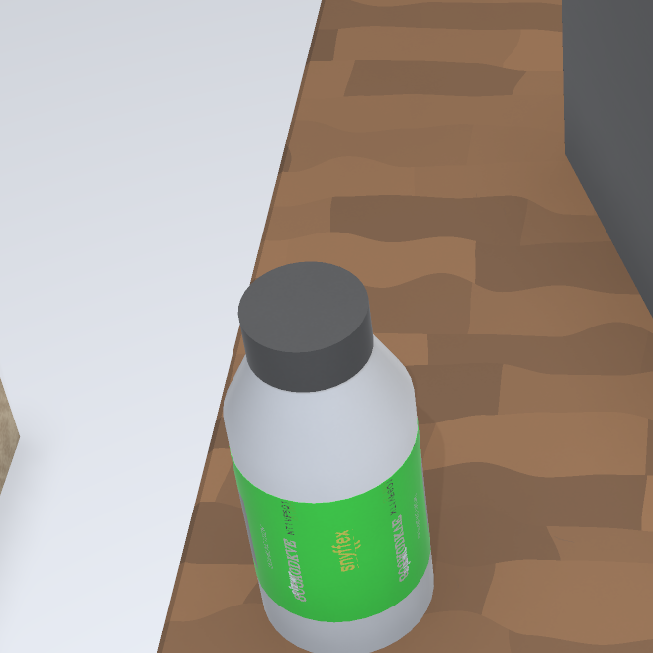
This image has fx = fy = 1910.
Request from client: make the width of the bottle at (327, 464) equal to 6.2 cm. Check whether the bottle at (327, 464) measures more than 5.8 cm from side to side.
no
